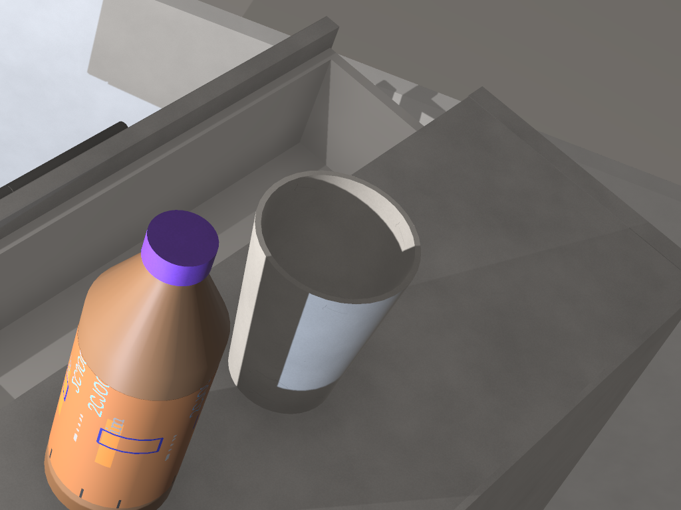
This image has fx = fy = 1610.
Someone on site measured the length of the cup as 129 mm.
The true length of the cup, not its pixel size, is 129 mm.
